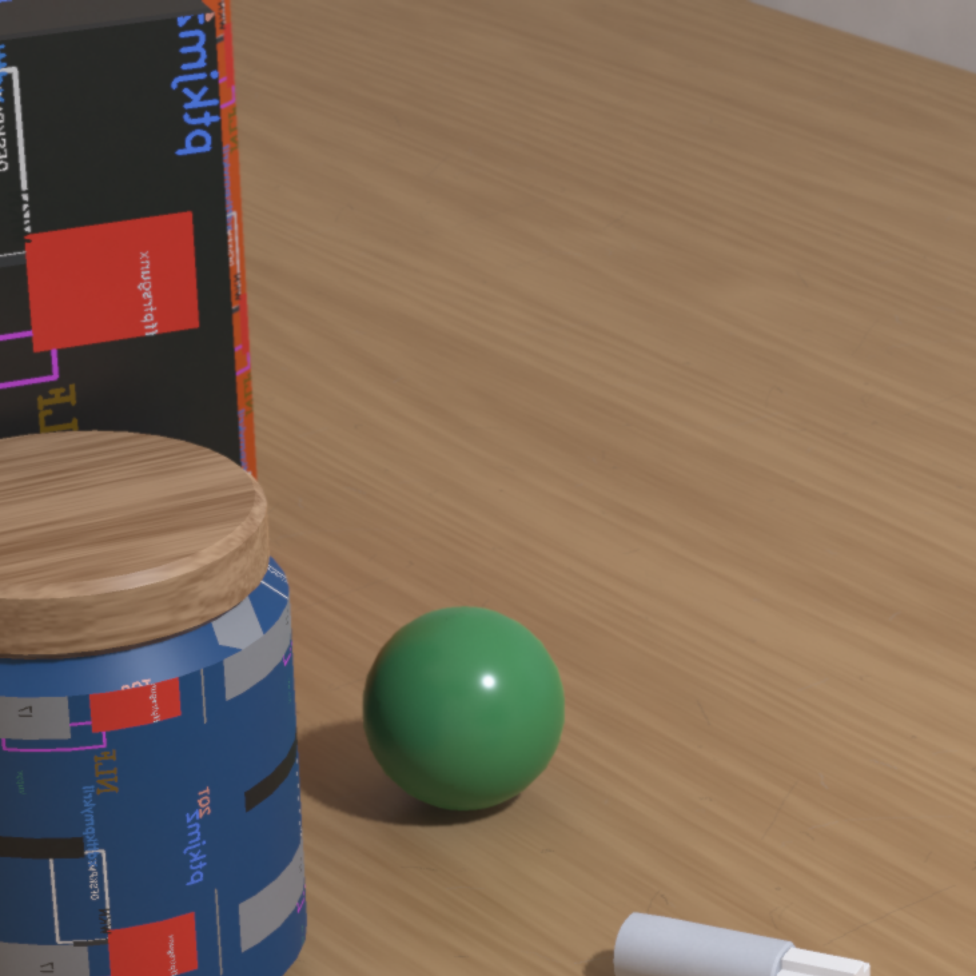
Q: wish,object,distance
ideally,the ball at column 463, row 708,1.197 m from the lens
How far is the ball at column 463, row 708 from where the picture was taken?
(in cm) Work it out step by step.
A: True size ≈ 4.2 cm
Opposite edges: (362, 708), (564, 708)
Apparent size = 564 − 362 = 202 px
Focal length ≈ 4040 px
Depth = focal length × true size ÷ apparent size = 4040 × 4.2 ÷ 202 = 84.0 cm
